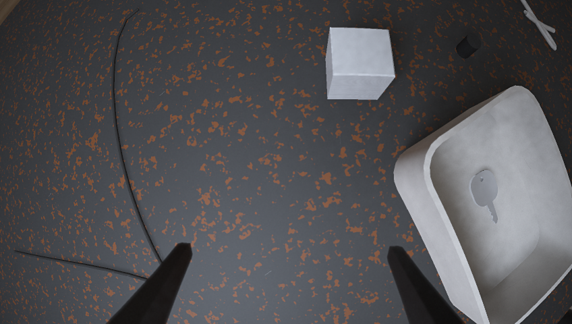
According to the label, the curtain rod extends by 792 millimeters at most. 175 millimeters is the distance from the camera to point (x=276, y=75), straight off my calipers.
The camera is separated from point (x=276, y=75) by 175 millimeters.
